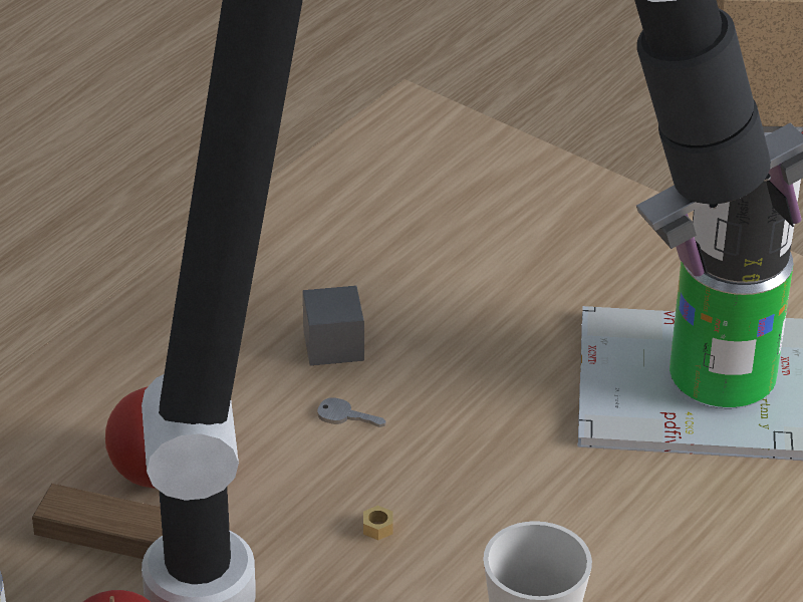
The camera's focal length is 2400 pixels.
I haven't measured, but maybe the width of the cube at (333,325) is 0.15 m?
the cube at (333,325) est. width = 0.04 m
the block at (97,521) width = 0.04 m
